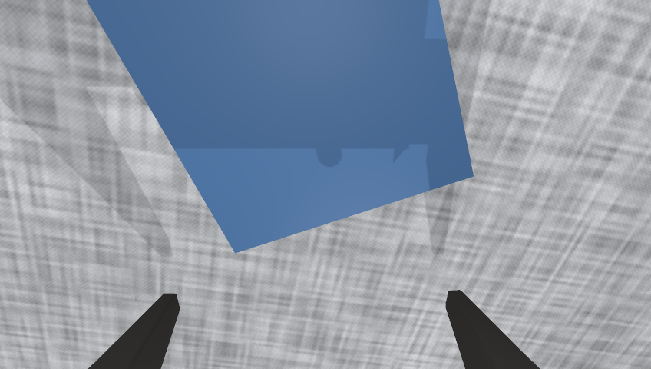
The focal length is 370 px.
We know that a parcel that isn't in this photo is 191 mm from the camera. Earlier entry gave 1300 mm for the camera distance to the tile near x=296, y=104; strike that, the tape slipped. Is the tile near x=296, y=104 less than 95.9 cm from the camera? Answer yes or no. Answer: yes
